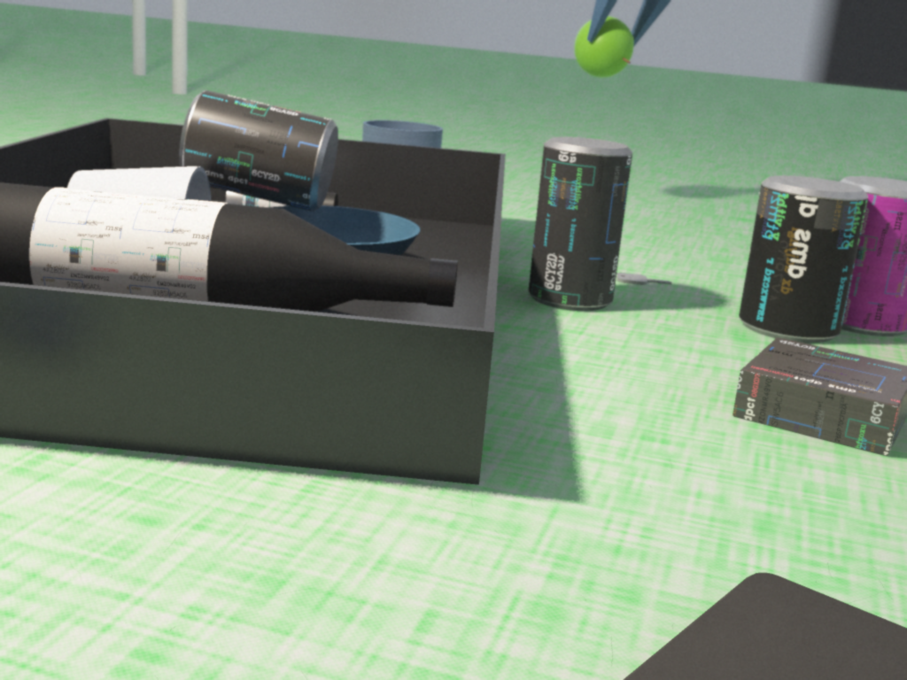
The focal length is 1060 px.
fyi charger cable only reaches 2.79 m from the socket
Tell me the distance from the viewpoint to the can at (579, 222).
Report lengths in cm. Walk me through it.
Real size ≈ 6.4 cm
Edges: (536, 218), (622, 229)
Size in pixels = √((622 - 536)² + (229 - 218)²) = 87 px
Depth = focal length × real size / size in pixels = 1060 × 6.4 / 87 = 78.0 cm
